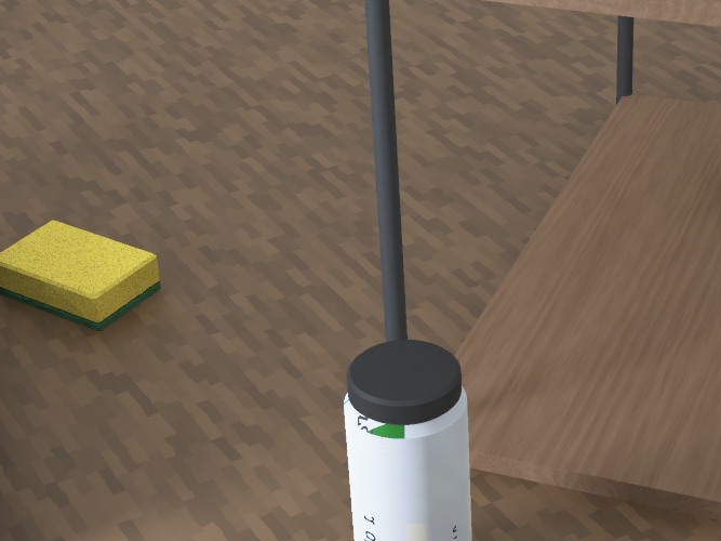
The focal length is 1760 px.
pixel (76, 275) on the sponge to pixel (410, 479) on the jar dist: 411 mm
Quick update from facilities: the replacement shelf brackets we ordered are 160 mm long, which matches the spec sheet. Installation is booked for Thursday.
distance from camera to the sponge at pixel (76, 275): 1225 mm
